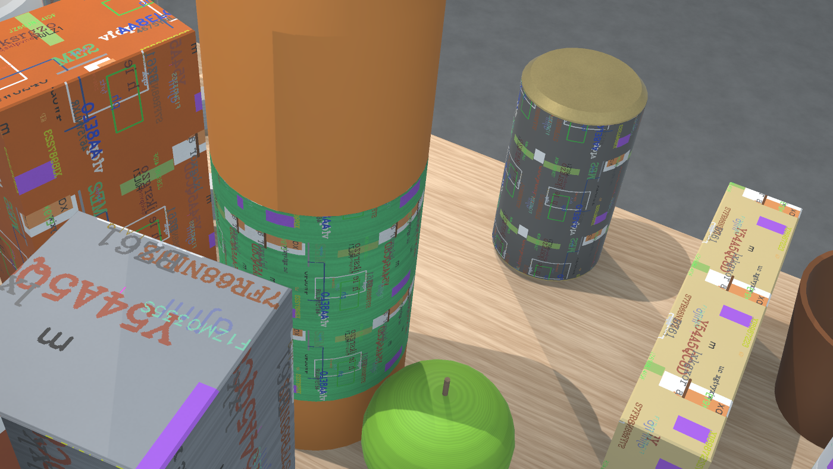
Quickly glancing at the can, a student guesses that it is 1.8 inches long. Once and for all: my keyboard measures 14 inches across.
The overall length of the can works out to 5.2 inches.
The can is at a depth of 19.1 inches.
